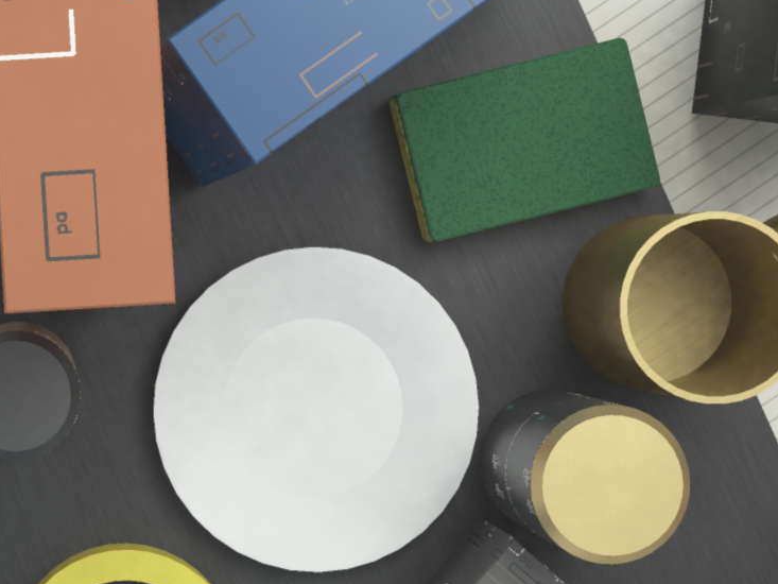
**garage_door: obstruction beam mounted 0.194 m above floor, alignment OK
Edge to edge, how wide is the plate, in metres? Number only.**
0.147

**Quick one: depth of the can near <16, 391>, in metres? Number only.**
0.955

